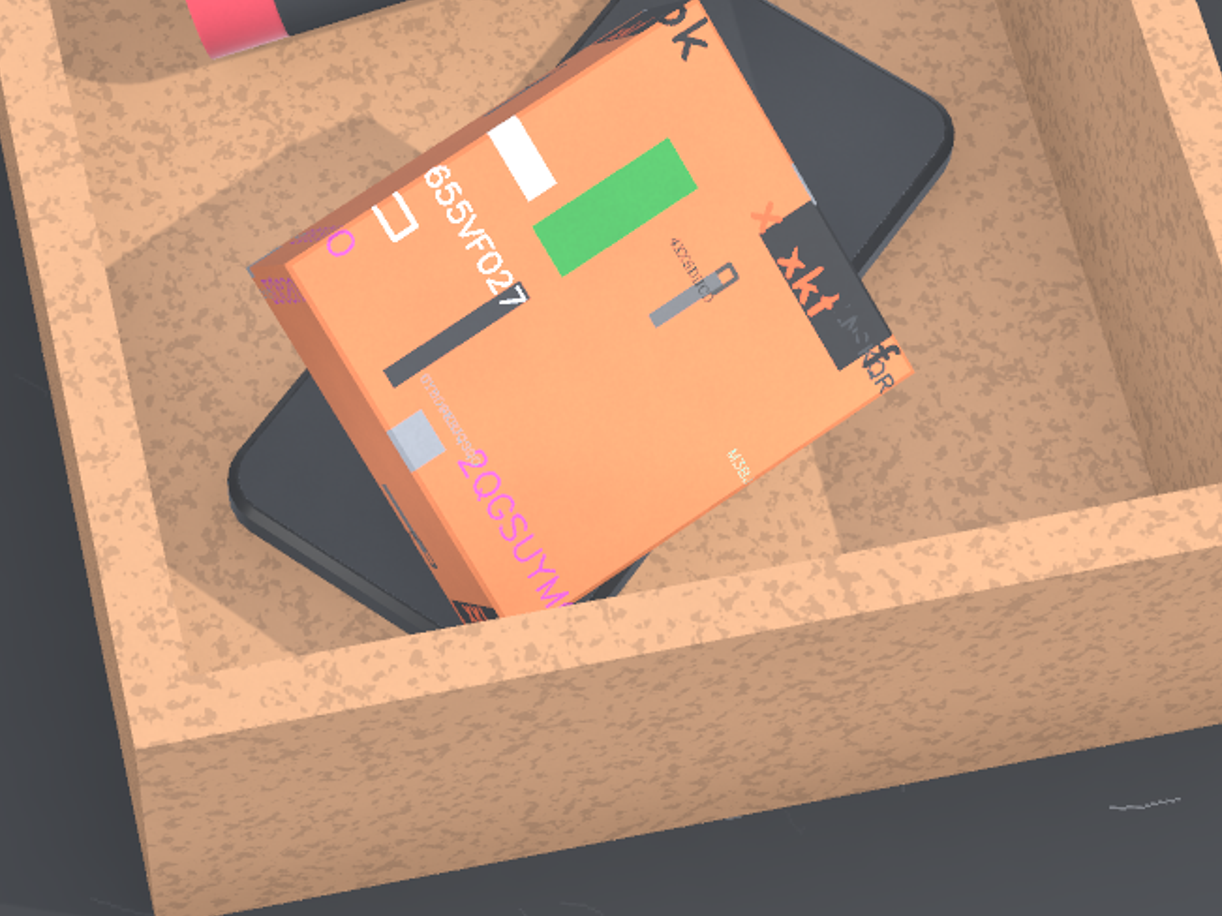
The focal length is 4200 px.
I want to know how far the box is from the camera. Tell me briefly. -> 70.1 cm from the camera.
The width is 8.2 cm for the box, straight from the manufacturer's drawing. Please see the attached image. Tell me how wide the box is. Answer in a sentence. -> That's given as 8.2 cm.
